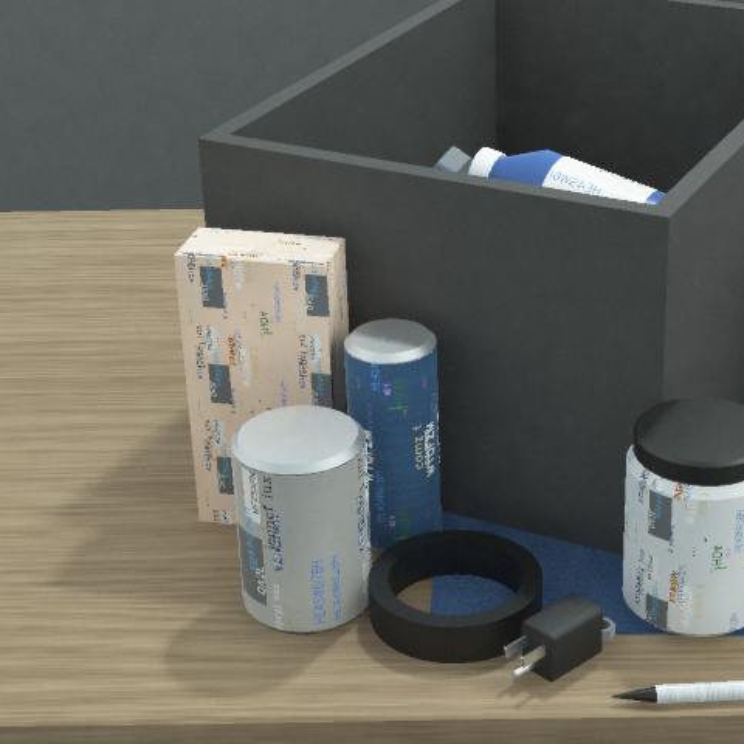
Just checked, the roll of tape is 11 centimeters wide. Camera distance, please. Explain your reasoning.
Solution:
Real span ~ 11.0 cm (from the question)
Edges: (369, 596), (541, 596)
Span in the image = 541 - 369 = 172 px
Focal length ~ 1850 px
Distance = focal length * real span / span in the image = 1850 * 11.0 / 172 = 118.3 cm
